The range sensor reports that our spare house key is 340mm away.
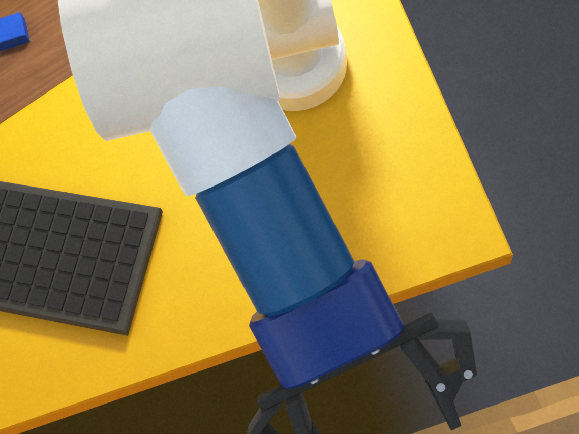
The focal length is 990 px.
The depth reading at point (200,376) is 1697mm.
